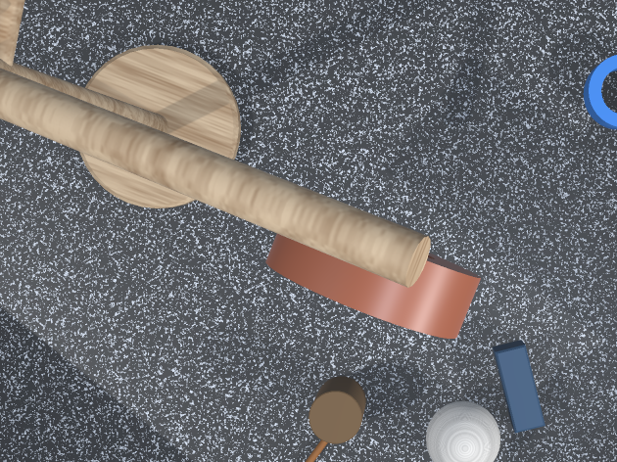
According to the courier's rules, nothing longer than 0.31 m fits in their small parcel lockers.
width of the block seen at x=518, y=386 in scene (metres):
0.021
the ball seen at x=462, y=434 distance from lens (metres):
0.589
